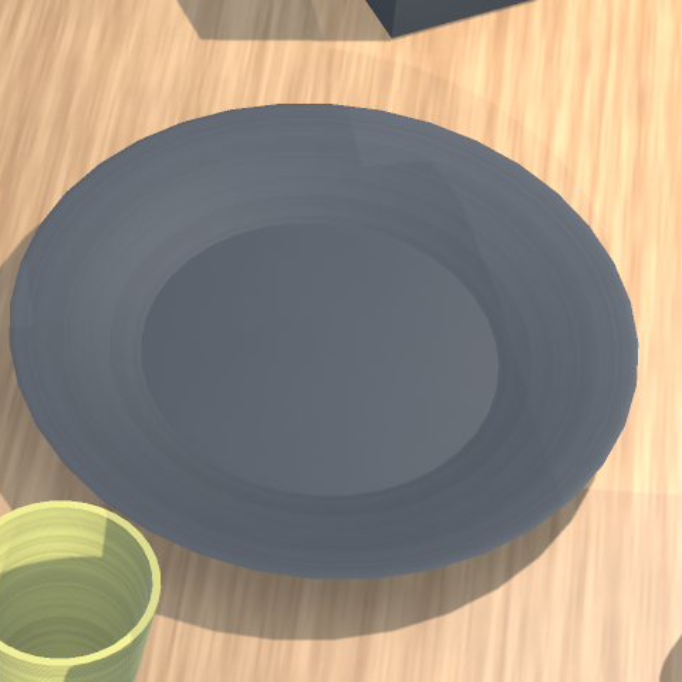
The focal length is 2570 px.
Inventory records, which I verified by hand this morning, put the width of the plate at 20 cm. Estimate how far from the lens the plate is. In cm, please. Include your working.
Actual span ≈ 20.0 cm, as given
Opposite edges: (10, 341), (637, 341)
Span in pixels = 637 − 10 = 627 px
Distance = focal length × actual span ÷ span in pixels = 2570 × 20.0 ÷ 627 = 82.0 cm
